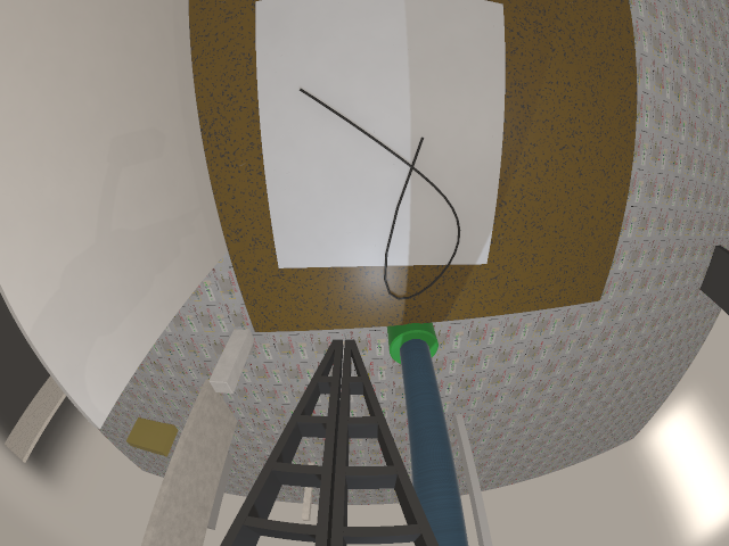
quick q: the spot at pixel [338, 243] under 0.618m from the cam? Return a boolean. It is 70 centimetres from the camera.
false
